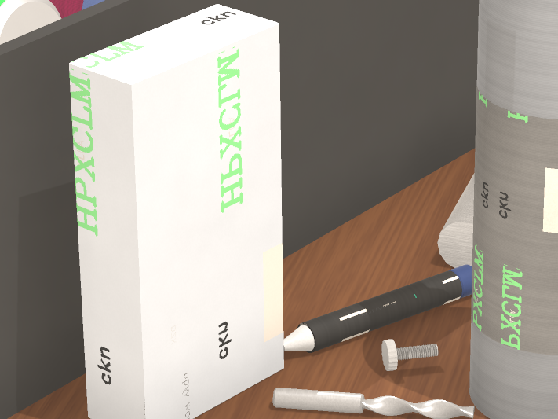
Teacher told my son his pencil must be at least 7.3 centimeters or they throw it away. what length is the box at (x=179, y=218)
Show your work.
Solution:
Distance: about 107.6 cm
Opposite edges: (172, 21), (193, 418)
Size in the image = sqrt((193 - 172)^2 + (418 - 21)^2) = 398 px
Focal length: about 2460 px
Physical size = distance * size in the image / focal length = 107.6 * 398 / 2460 = 17.4 cm
